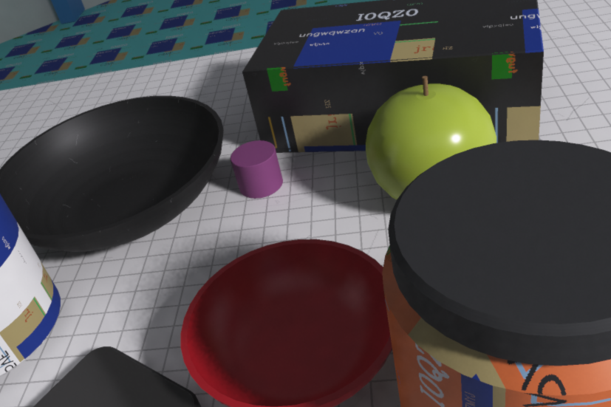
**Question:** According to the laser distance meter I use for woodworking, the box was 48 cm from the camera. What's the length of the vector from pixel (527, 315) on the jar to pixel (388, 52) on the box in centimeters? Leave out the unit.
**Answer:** 32

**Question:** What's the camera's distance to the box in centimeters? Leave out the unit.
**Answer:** 48

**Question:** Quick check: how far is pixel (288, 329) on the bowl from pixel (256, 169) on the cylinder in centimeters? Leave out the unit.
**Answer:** 15

